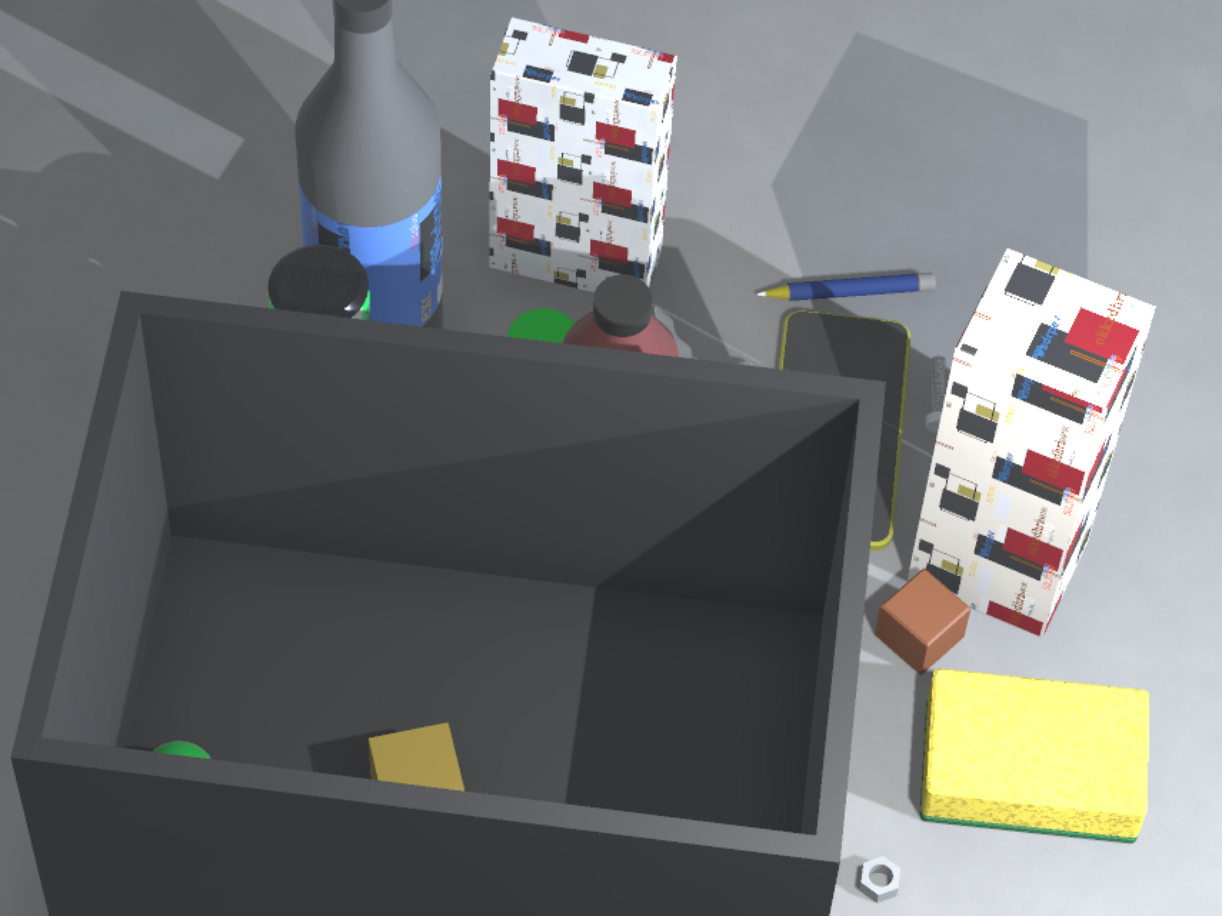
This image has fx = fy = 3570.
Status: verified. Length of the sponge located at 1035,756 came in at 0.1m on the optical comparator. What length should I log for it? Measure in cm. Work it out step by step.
Actual size = 10.0 cm (given)
So the length is 10.0 cm.
